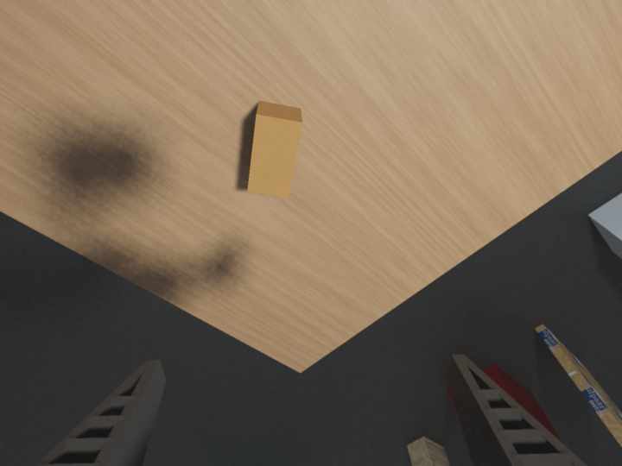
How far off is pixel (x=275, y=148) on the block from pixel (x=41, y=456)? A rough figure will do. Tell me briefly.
Just about 95 in.
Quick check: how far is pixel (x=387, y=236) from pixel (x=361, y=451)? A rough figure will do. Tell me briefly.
Around 82 in.
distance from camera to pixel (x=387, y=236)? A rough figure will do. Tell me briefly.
The camera is 14 in from pixel (x=387, y=236).
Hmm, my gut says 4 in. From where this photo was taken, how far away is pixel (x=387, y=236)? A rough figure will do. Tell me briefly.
Roughly 14 in from the viewpoint.
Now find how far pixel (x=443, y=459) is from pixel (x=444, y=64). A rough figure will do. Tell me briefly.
89 in
